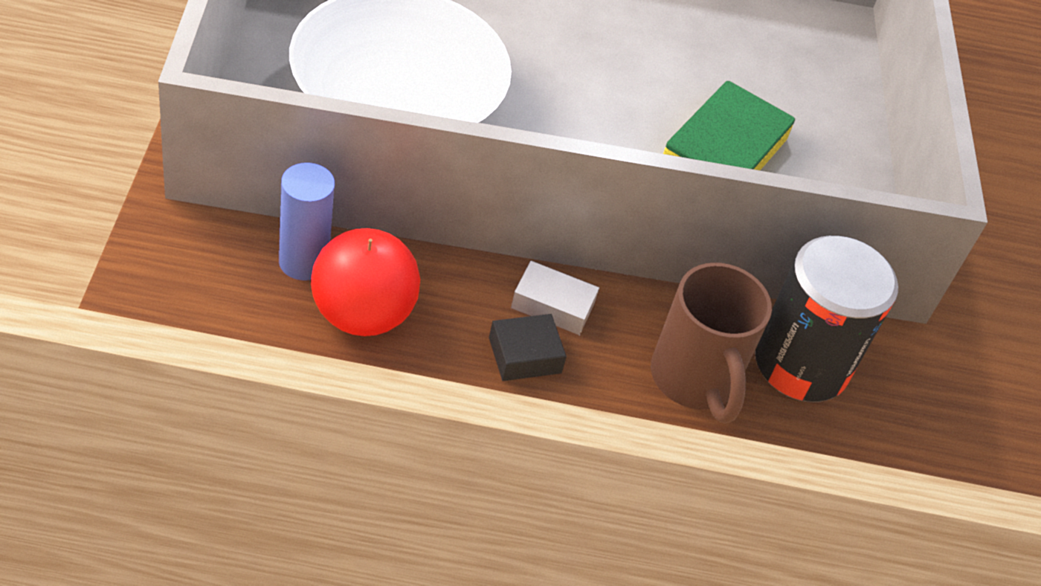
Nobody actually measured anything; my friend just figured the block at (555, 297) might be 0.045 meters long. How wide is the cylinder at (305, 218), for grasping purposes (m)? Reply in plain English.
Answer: The width of the cylinder at (305, 218) is 0.036 meters.
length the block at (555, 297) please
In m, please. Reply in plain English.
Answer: The true length of the block at (555, 297), not its pixel size, is 0.057 meters.
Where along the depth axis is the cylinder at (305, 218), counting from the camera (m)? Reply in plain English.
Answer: The distance from the camera to the cylinder at (305, 218) is 0.998 meters.
